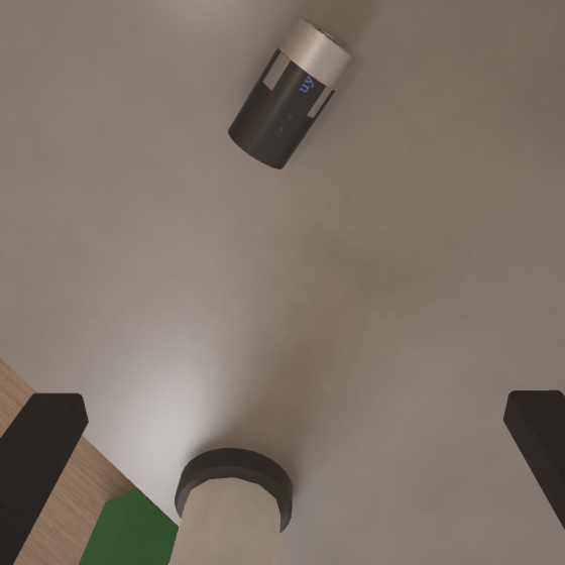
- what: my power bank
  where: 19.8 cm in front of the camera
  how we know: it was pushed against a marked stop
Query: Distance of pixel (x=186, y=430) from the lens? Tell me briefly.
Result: Approximately 36.6 cm.
